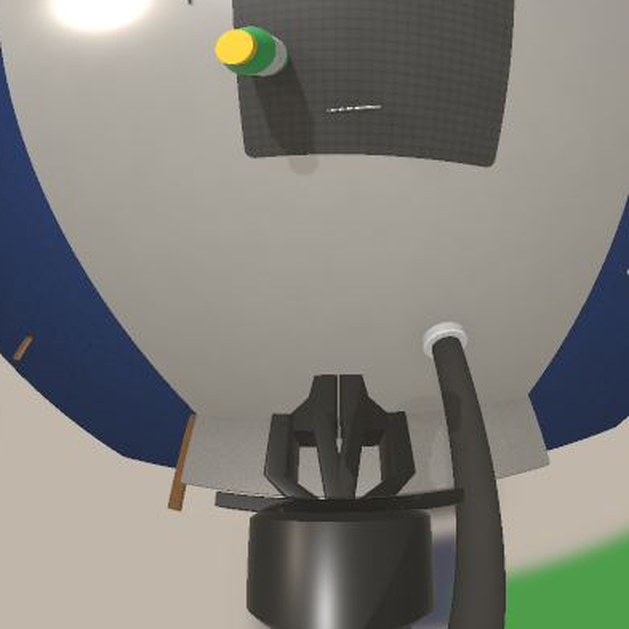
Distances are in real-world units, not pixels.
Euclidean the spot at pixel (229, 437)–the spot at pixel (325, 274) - 60.8 cm
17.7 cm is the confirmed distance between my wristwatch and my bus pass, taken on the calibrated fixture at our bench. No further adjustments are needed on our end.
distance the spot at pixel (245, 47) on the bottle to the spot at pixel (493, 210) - 36.3 cm
